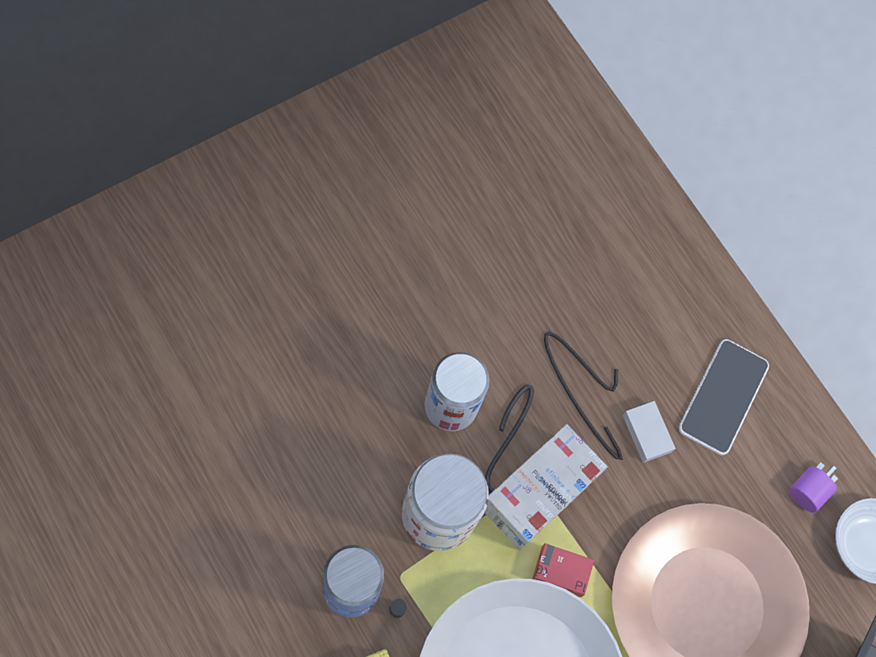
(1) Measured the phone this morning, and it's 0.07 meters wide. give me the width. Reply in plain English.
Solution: Based on your figure, 0.07 meters.
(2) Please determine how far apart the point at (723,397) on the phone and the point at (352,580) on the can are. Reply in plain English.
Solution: 0.55 meters
